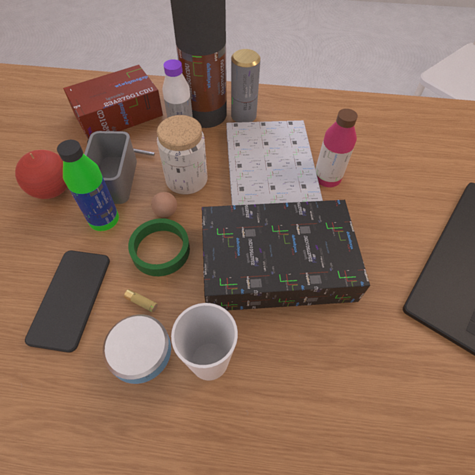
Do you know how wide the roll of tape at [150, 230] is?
~3.6in

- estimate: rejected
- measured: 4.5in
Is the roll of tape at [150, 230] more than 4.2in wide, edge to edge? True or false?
true

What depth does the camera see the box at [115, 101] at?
~34.5in

